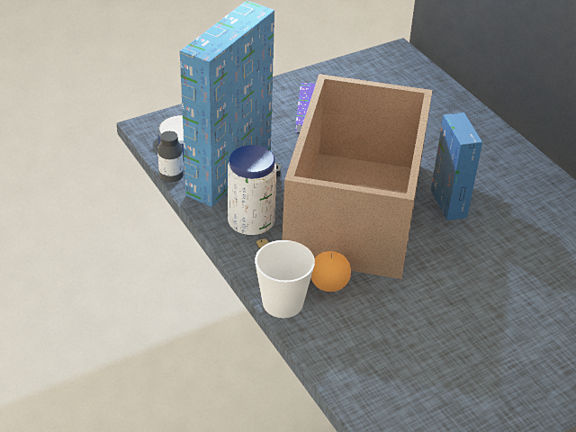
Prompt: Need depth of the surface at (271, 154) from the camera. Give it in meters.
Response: About 1.65m.

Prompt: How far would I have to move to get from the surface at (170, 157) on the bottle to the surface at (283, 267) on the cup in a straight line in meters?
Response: About 0.32m.

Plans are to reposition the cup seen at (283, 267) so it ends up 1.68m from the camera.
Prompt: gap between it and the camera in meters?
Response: About 1.59m.

